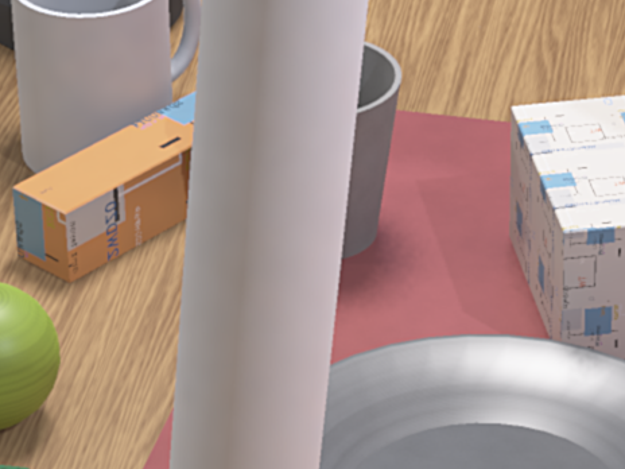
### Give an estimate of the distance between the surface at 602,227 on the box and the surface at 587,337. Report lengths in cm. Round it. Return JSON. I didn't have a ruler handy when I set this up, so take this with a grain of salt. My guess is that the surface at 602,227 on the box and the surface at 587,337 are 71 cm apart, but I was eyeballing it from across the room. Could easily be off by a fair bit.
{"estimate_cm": 6}

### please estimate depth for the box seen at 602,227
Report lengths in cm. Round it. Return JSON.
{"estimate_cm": 171}

